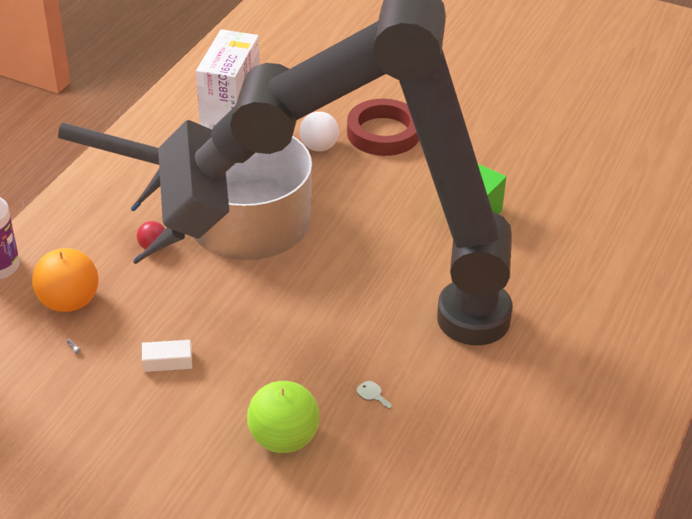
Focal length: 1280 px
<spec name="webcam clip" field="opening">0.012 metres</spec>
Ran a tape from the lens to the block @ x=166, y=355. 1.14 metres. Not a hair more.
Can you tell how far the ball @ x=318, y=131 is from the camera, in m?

That's 1.36 metres.

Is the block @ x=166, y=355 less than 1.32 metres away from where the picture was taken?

yes

